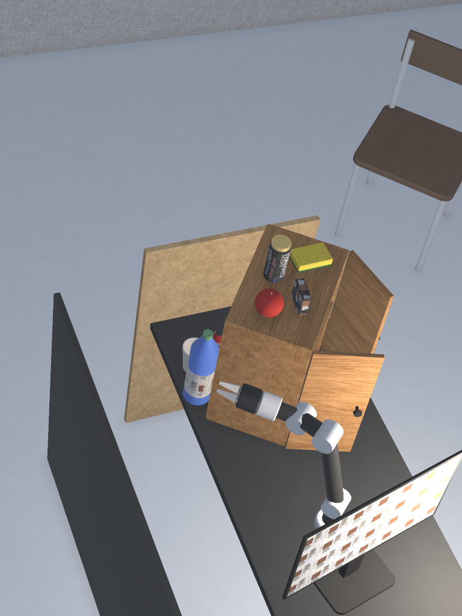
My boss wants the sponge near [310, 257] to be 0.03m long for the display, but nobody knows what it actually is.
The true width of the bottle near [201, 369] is 0.08m.
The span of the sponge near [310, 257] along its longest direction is 0.12m.
